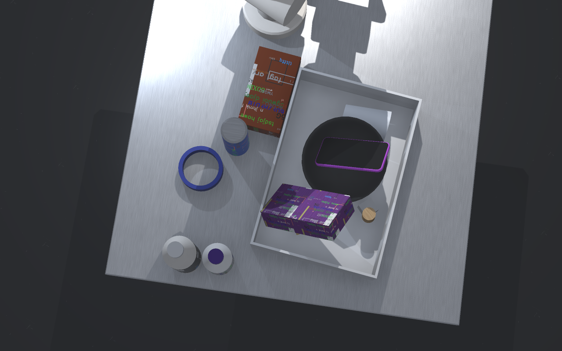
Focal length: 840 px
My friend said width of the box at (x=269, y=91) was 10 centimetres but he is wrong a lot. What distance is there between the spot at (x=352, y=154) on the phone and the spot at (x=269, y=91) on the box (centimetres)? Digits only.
23

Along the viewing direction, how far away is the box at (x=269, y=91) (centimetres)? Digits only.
177

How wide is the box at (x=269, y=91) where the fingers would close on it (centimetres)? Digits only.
9

